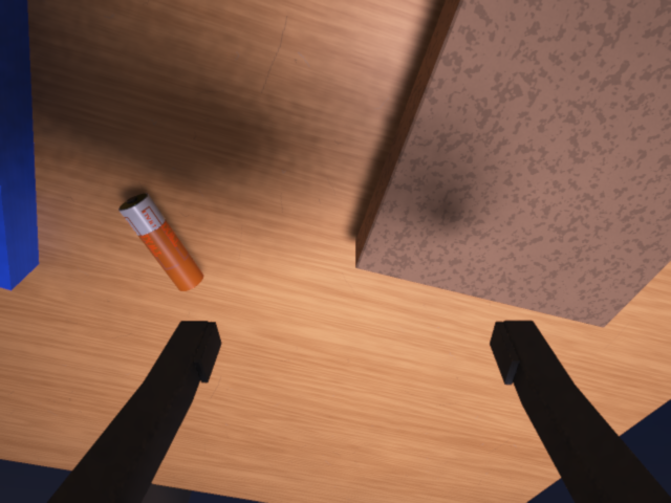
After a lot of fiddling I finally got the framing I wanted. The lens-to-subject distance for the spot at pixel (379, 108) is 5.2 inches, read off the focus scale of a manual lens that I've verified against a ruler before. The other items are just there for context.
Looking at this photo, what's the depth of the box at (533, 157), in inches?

Approx. 4.8 inches.

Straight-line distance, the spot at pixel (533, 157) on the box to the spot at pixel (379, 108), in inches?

Approx. 2 inches.

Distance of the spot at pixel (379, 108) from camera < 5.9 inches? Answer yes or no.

Yes.

